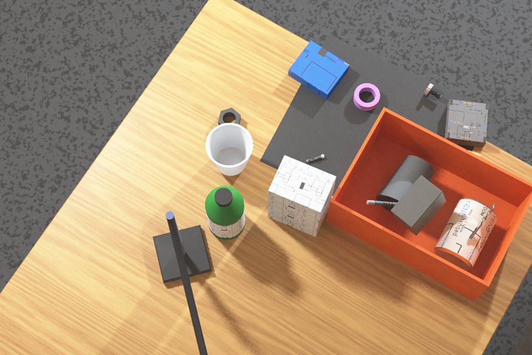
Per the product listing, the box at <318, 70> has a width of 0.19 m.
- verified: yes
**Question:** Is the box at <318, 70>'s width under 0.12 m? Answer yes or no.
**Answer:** No.

